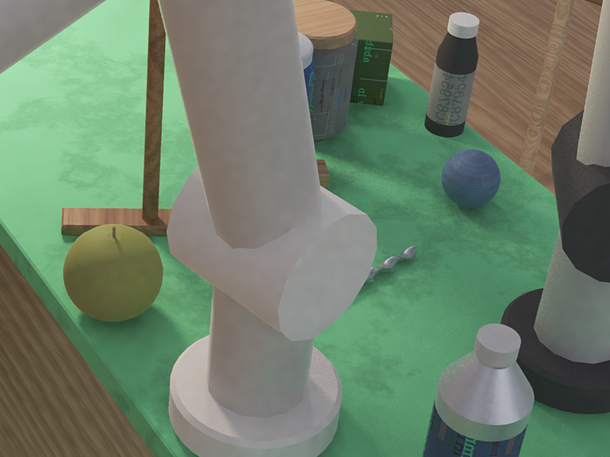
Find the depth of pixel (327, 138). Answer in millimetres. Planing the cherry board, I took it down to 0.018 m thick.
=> 1408
